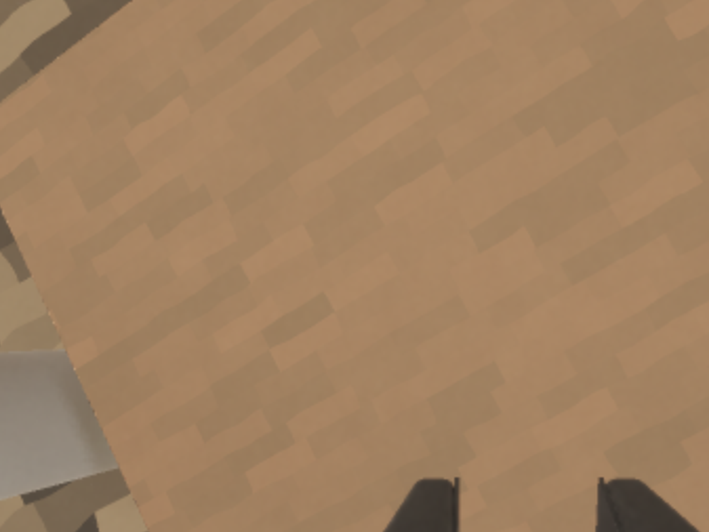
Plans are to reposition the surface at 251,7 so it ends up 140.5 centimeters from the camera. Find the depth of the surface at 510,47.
23.4 centimeters.
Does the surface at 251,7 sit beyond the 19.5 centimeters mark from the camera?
Yes.
